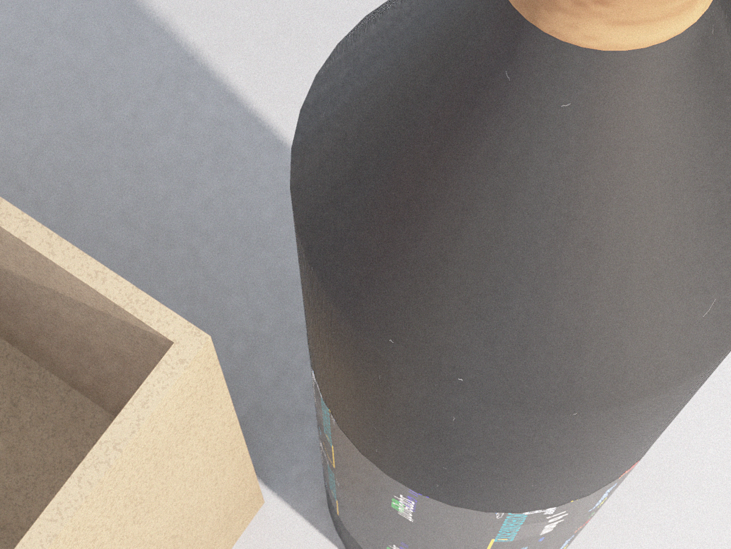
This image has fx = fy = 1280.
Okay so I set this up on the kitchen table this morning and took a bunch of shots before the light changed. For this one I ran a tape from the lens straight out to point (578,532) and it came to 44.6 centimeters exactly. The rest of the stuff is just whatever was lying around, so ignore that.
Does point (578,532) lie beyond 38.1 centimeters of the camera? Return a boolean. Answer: True
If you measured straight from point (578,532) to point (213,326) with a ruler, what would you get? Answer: Around 20.3 centimeters
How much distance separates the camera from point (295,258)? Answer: Around 58.7 centimeters
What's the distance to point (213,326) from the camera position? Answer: Around 57.5 centimeters
